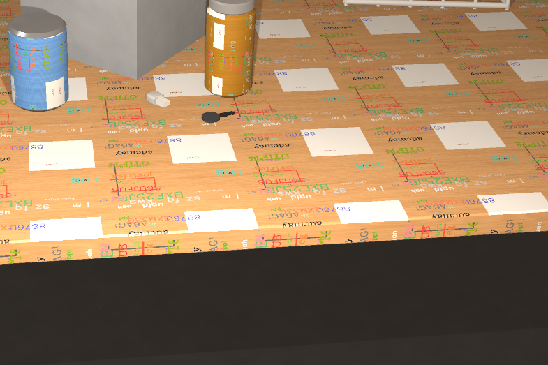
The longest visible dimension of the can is 0.13 meters.
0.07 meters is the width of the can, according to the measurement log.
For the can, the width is 0.07 meters.
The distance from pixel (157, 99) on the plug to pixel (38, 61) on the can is 0.16 meters.
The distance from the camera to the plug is 1.41 meters.
